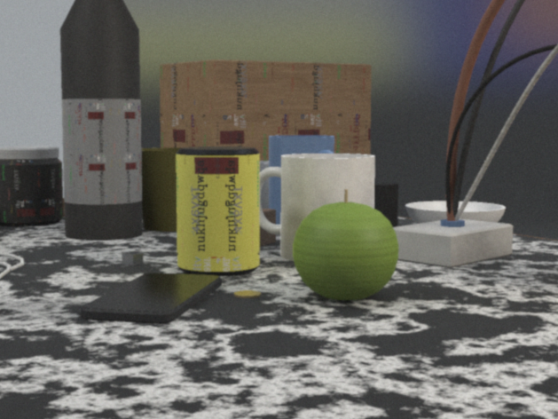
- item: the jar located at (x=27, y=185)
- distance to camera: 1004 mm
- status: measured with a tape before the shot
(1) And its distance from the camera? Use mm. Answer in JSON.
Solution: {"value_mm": 1004}
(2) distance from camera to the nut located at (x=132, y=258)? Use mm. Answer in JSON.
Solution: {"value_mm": 767}
